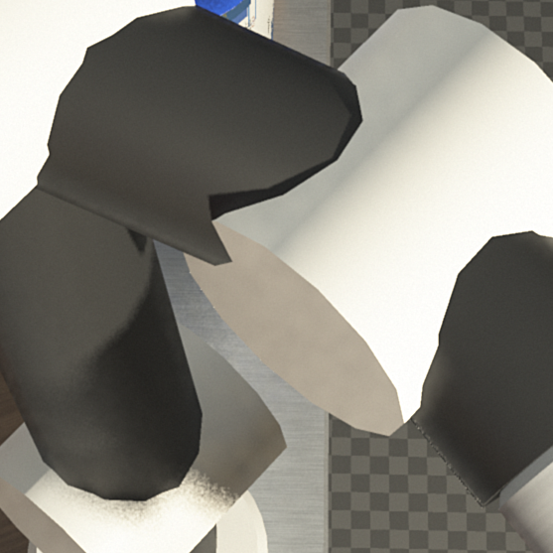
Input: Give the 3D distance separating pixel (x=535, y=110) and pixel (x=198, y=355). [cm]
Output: 22.7 cm.
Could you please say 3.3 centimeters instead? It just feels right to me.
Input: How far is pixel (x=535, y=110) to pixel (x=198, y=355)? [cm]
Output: 22.7 cm.
